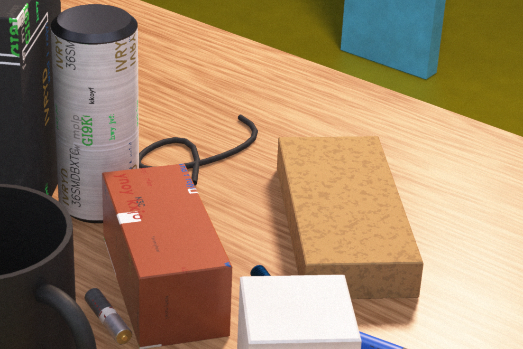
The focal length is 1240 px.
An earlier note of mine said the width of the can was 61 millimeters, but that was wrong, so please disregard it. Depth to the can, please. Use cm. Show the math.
Real size ≈ 5.2 cm
Edge pixels: (54, 114), (138, 113)
Size in pixels = √((138 - 54)² + (114 - 113)²) = 84 px
Depth = focal length × real size / size in pixels = 1240 × 5.2 / 84 = 76.8 cm
